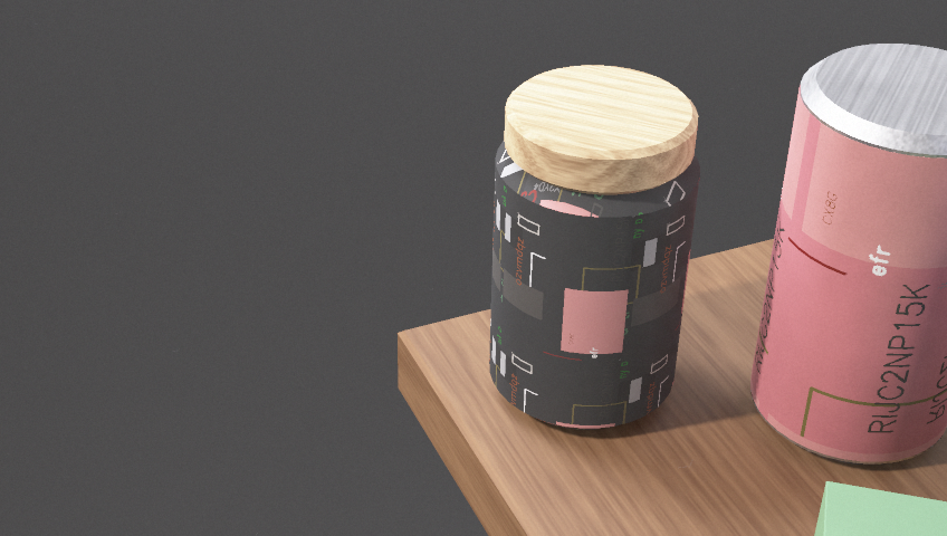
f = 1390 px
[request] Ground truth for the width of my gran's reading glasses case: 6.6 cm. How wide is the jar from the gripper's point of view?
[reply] 6.1 cm.
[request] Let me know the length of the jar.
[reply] 11.7 cm.
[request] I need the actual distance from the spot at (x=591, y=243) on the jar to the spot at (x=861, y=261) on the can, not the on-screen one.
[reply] 7.9 cm.
